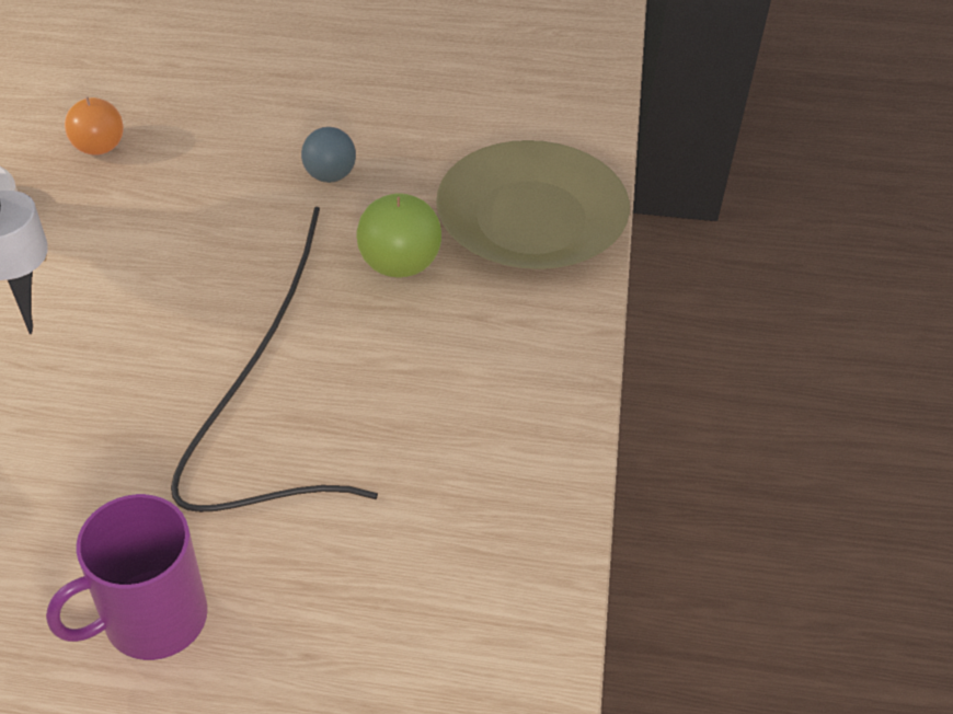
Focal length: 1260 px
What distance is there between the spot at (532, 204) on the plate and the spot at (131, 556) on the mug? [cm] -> 55.8 cm
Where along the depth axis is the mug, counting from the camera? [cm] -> 98.5 cm
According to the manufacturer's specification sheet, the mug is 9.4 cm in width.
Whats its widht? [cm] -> 9.4 cm
